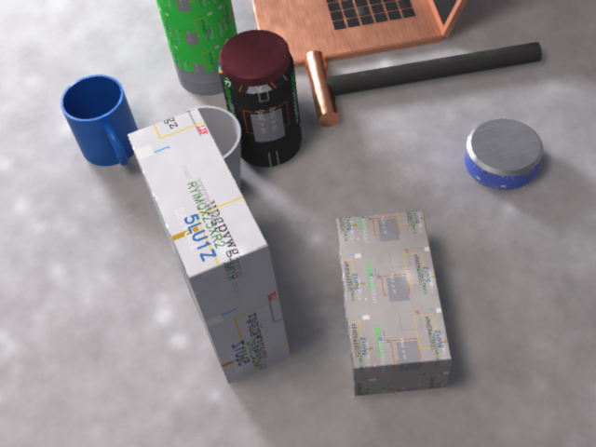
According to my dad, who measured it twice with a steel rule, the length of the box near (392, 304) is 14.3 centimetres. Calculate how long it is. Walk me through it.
Real size = 14.3 cm (as stated)
Answer: 14.3 cm
